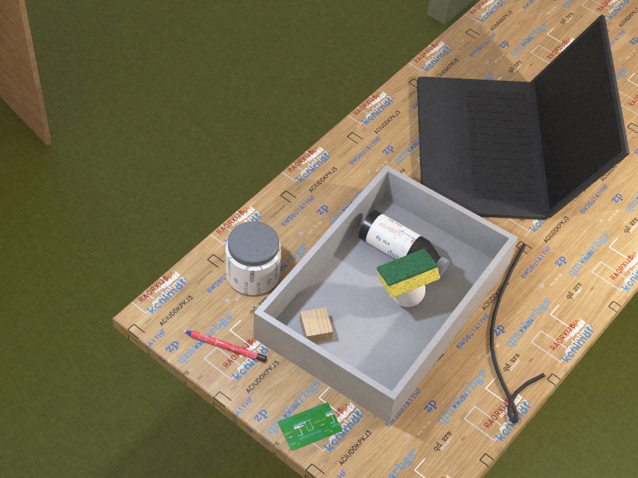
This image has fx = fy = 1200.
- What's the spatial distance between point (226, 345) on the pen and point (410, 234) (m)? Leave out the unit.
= 0.36
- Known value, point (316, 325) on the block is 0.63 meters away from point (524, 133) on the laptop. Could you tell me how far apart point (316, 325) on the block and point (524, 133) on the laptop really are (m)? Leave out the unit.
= 0.63
